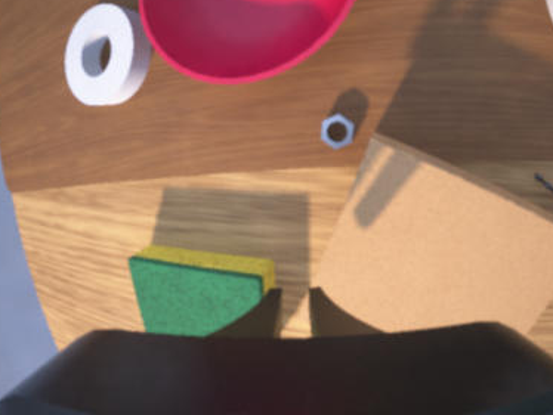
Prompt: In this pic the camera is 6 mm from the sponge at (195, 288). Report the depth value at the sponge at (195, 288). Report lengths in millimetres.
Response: That 6 mm doesn't fit this picture. I'd estimate 207 mm.

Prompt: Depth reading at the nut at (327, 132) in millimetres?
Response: 175 mm.

